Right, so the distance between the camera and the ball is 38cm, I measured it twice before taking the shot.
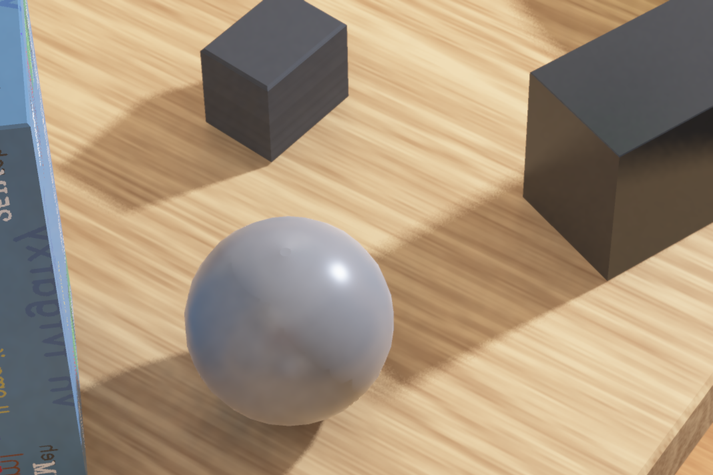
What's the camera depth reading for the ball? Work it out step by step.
Distance = 38.0 cm (from the question)
No estimate is needed, so the answer is 38.0 cm.
